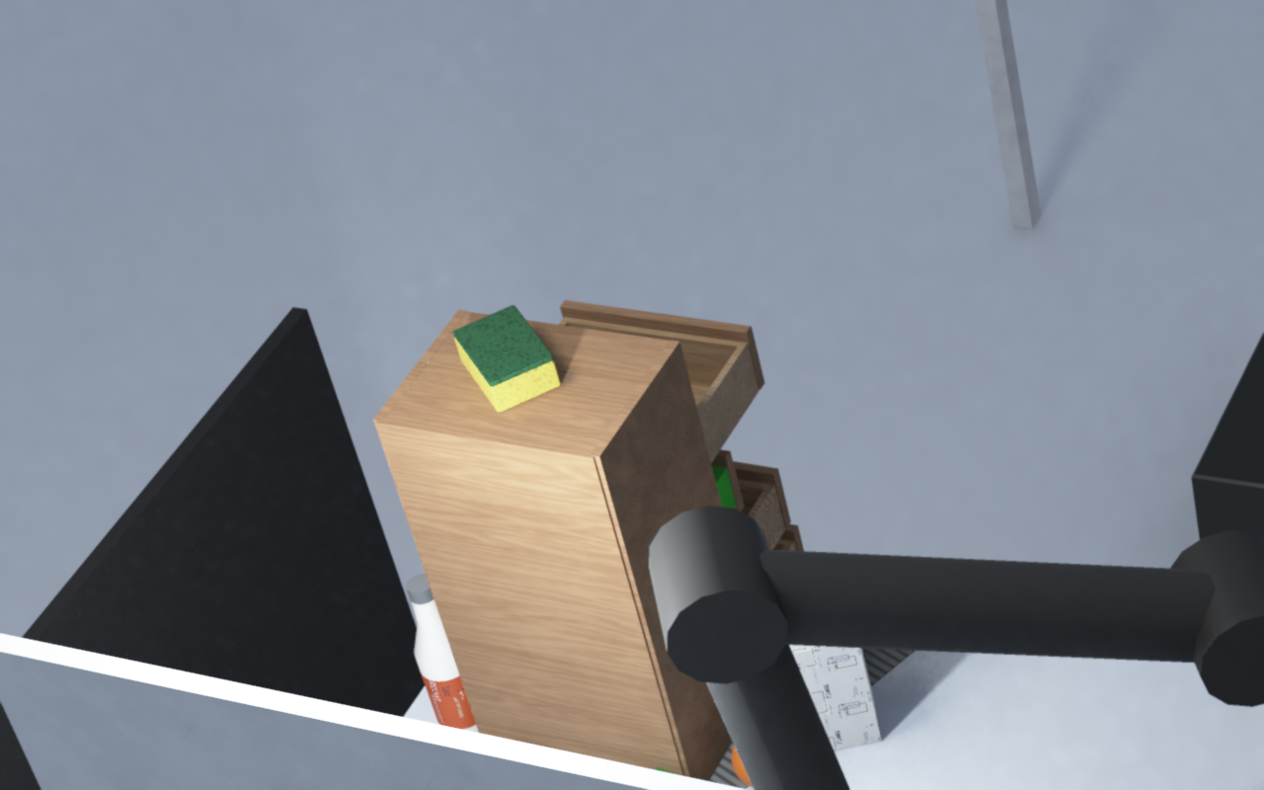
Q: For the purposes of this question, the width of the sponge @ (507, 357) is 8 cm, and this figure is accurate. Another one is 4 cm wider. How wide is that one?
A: 12 cm.
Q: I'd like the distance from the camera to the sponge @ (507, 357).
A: About 330 cm.
